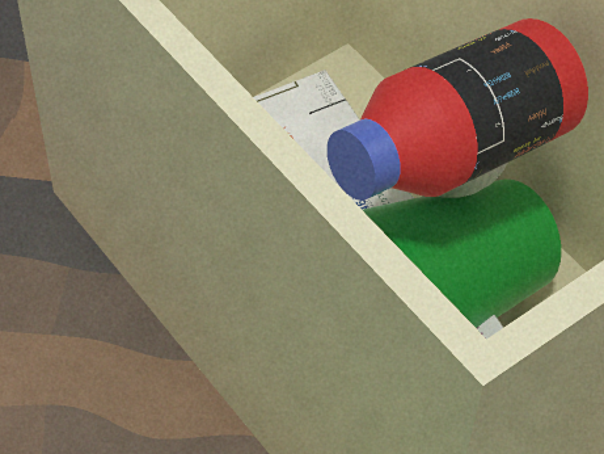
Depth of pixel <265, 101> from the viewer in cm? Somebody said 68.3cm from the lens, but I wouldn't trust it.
76.6cm
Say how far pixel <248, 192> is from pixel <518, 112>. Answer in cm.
12.8cm
